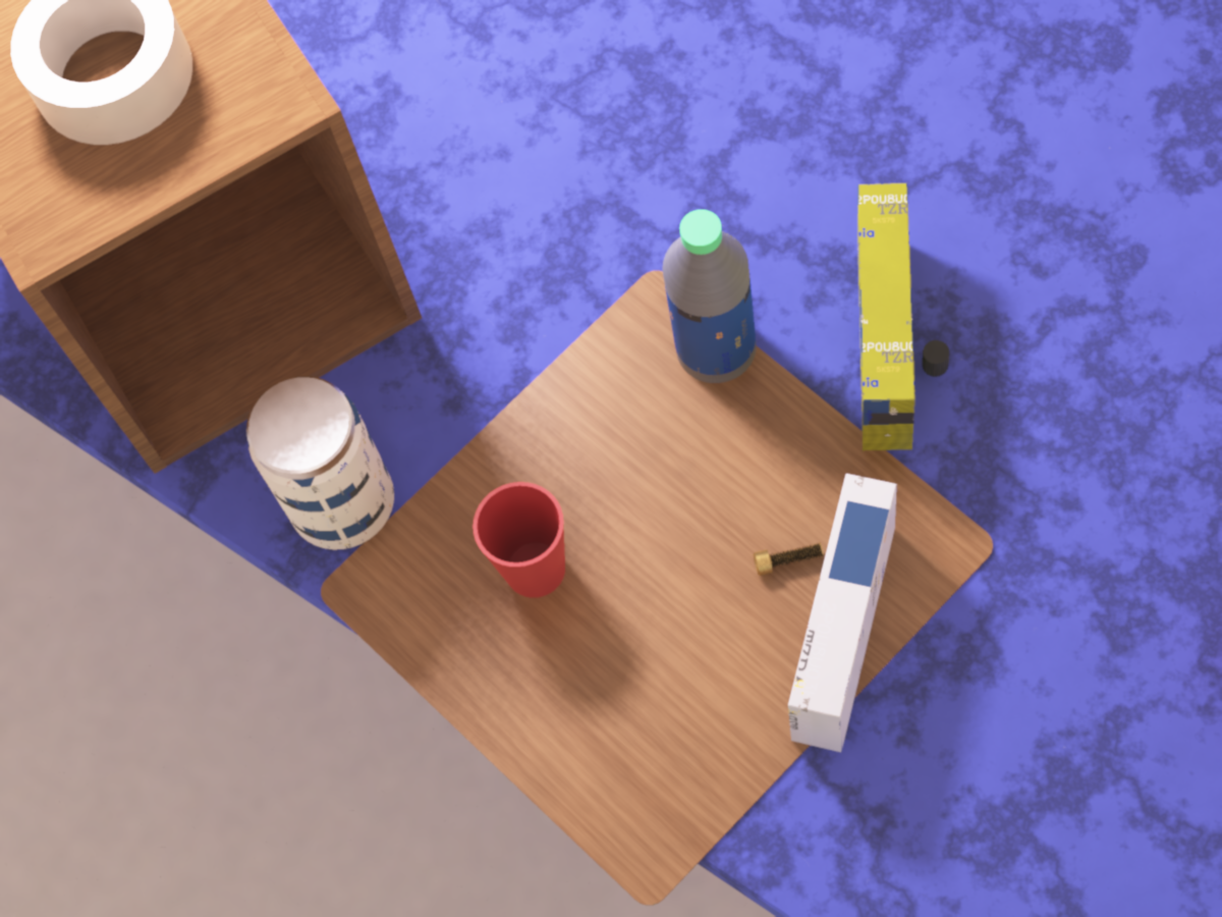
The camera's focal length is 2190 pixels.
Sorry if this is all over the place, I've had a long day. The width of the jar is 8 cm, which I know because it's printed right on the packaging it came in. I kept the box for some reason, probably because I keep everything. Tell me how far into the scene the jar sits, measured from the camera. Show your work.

Actual size ≈ 8.0 cm (from the question)
Opposite edges: (271, 490), (369, 434)
Apparent size = √((369 - 271)² + (490 - 434)²) = 113 px
Distance from the camera = focal length × actual size / apparent size = 2190 × 8.0 / 113 = 155.0 cm
